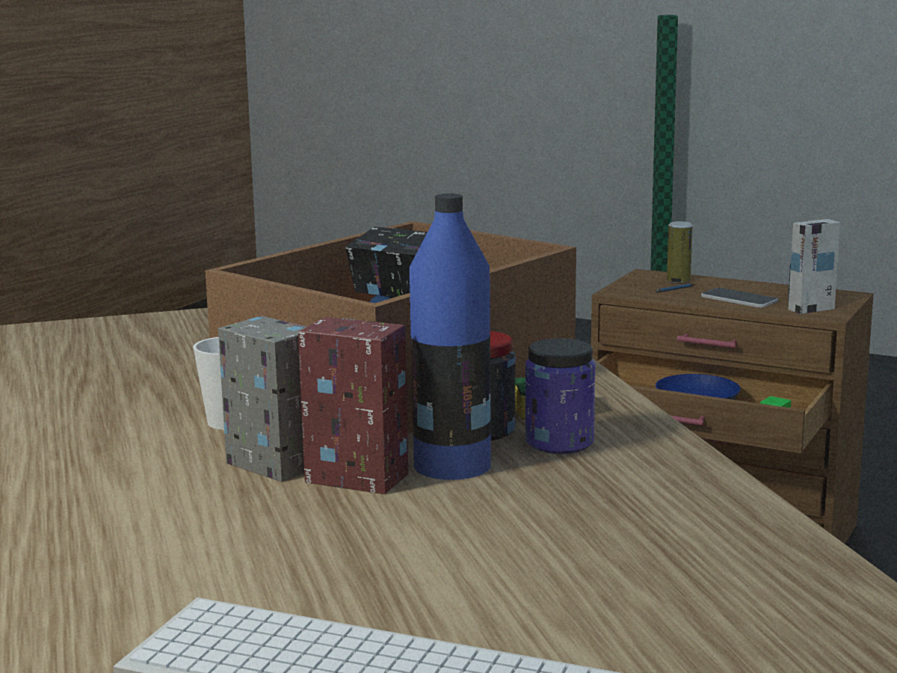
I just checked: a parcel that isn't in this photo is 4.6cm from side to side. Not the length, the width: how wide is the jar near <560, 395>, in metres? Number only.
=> 0.08
